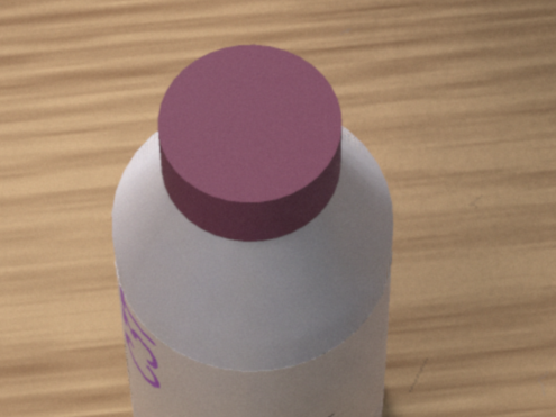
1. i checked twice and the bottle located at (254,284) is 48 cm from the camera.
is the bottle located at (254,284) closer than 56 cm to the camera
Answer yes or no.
Yes
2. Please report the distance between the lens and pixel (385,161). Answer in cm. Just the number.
58.6
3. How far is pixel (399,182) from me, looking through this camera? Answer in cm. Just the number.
58.4
